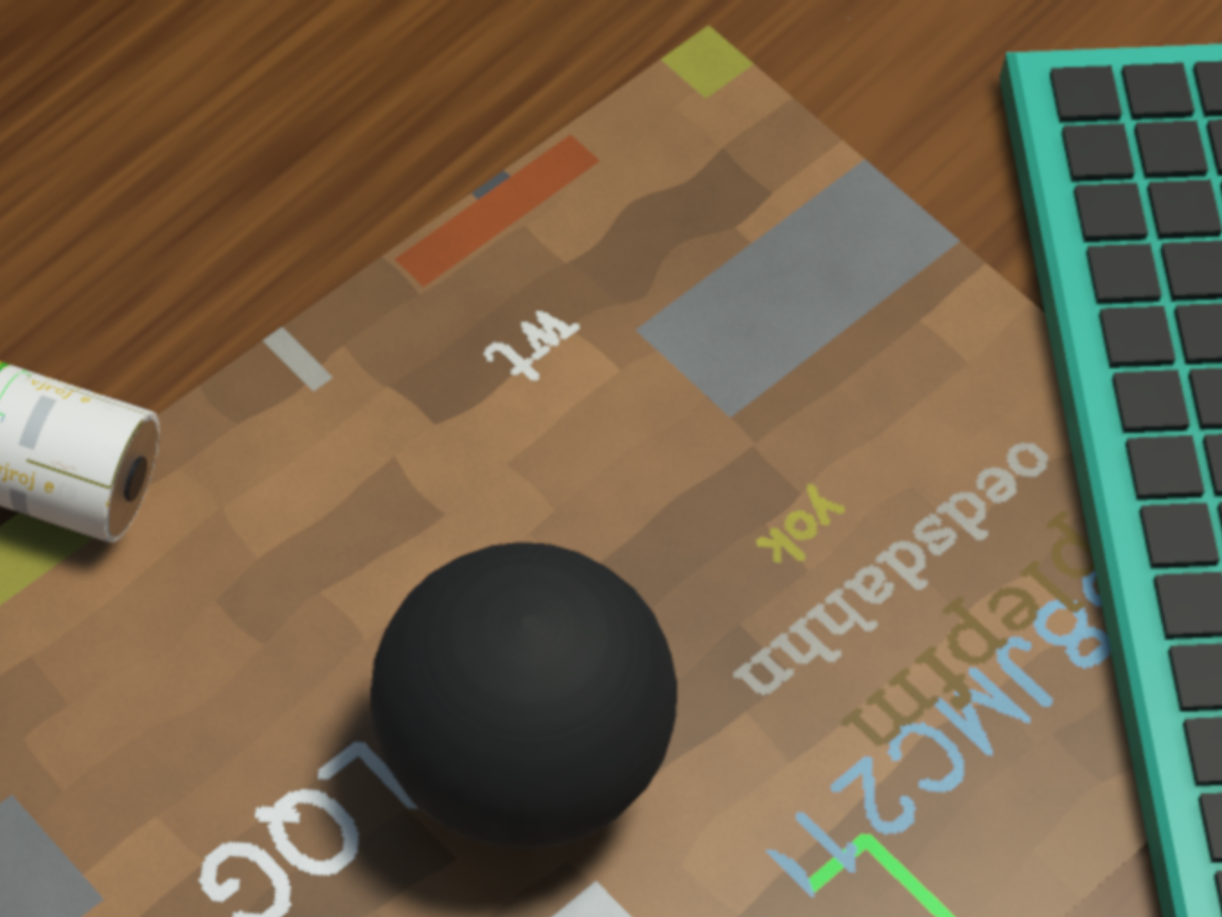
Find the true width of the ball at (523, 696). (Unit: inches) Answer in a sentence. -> I'd estimate 2.7 inches.
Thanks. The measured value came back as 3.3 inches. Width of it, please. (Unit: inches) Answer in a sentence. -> It's 3.3 inches.
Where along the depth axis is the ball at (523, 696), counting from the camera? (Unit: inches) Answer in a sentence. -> It's 30.6 inches away.
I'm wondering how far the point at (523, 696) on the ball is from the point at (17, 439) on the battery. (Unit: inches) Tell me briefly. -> 7.3 inches
